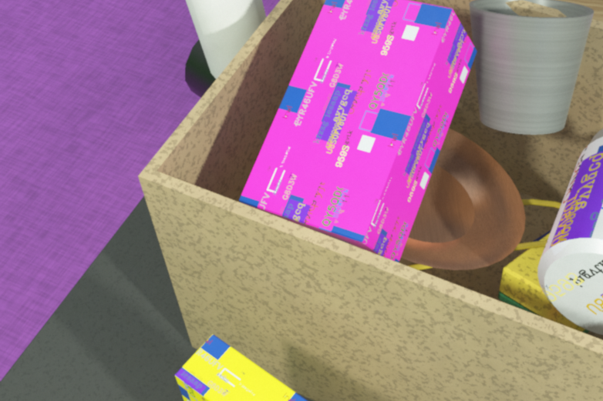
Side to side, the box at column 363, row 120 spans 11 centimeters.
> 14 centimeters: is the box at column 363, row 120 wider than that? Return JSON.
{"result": false}
